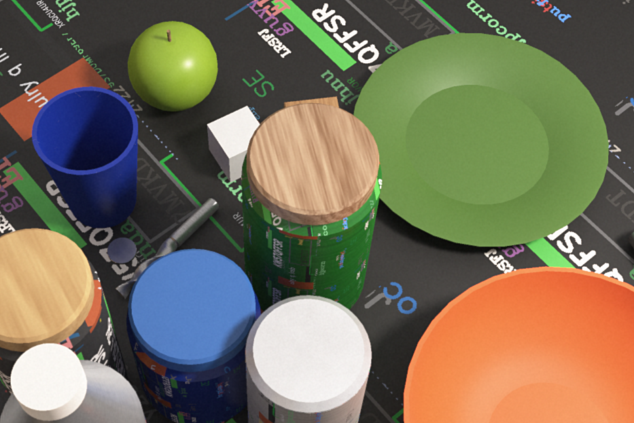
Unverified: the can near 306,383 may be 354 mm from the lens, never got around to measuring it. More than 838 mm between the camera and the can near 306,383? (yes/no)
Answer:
No
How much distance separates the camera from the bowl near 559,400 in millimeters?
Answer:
Its depth is about 689 mm.
